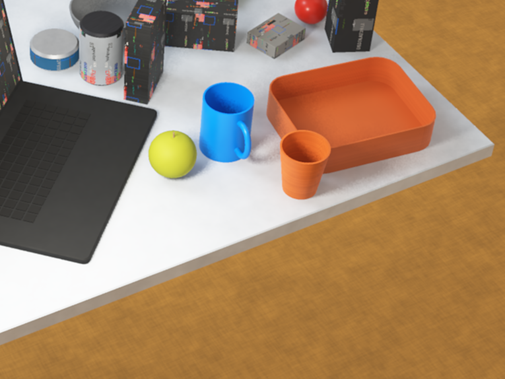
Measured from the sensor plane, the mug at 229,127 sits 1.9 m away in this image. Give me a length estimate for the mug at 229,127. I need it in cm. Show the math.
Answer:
Distance from the camera ~ 190.0 cm (your figure)
Edge pixels: (224, 162), (229, 81)
Size in the image = sqrt((229 - 224)**2 + (162 - 81)**2) = 81 px
Focal length ~ 1280 px
True size = distance from the camera * size in the image / focal length = 190.0 * 81 / 1280 = 12.0 cm
